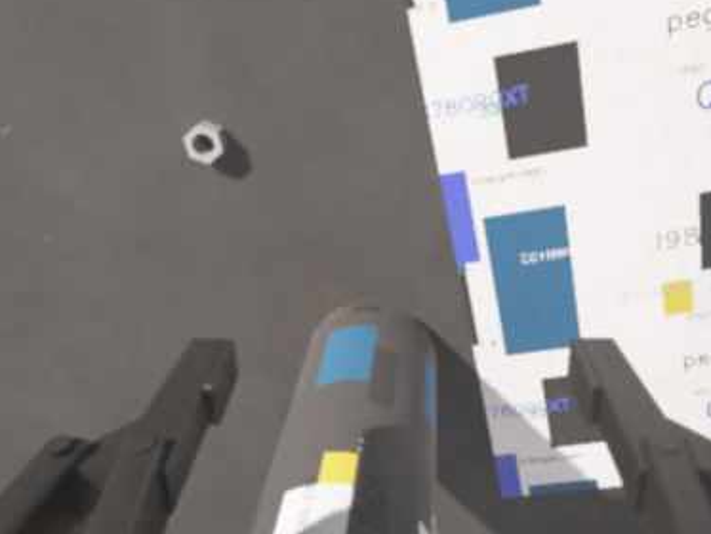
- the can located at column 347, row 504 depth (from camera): 17.4 centimetres
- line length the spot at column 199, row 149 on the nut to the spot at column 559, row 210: 13.6 centimetres
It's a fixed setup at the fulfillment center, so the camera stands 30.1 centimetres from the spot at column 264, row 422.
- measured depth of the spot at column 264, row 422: 30.1 centimetres
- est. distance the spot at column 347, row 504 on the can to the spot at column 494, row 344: 11.3 centimetres
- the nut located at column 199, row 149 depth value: 23.6 centimetres
